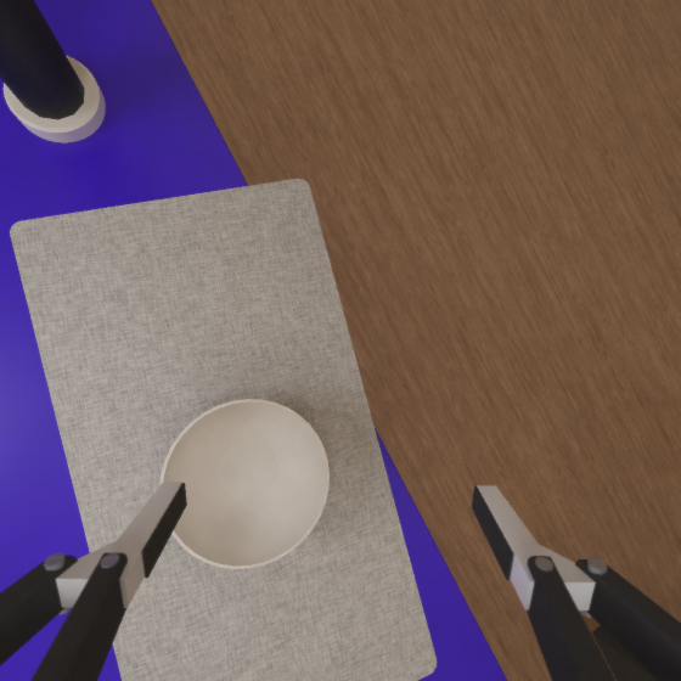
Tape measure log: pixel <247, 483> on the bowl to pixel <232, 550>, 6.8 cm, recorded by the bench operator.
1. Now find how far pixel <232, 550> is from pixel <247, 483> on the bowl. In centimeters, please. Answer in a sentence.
Between pixel <247, 483> on the bowl and pixel <232, 550>, the distance is 6.8 cm.
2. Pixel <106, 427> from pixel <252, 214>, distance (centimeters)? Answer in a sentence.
The direct distance between pixel <106, 427> and pixel <252, 214> works out to 28.9 cm.
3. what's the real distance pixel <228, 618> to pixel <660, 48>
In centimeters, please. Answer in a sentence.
The distance from pixel <228, 618> to pixel <660, 48> is 273.5 cm.
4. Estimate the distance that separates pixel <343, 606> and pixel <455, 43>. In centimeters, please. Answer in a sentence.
The segment joining pixel <343, 606> and pixel <455, 43> has a length of 195.1 cm.
